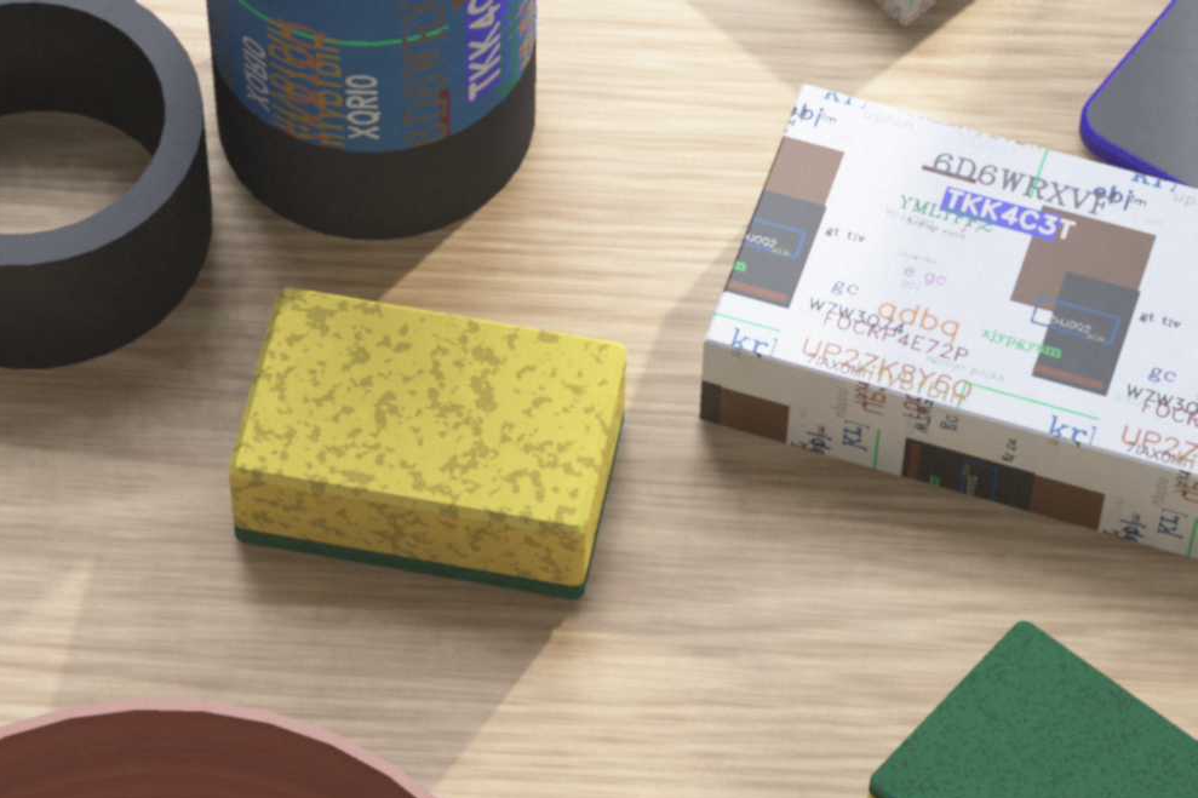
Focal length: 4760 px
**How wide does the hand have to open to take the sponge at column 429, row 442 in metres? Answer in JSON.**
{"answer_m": 0.07}

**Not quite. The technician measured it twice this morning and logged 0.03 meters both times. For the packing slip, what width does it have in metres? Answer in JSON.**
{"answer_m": 0.03}

